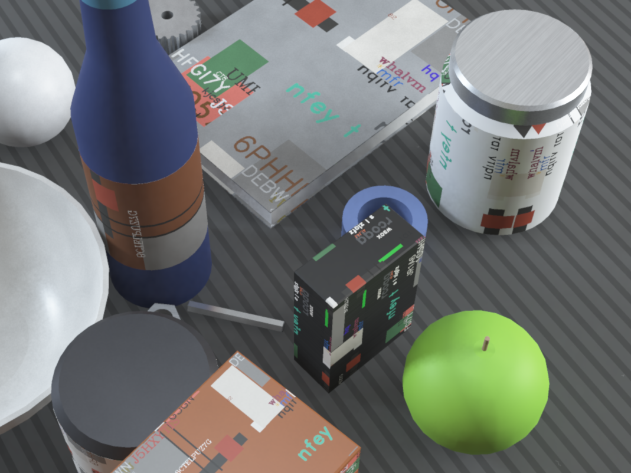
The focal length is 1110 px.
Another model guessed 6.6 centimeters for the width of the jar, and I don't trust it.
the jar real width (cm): 7.8
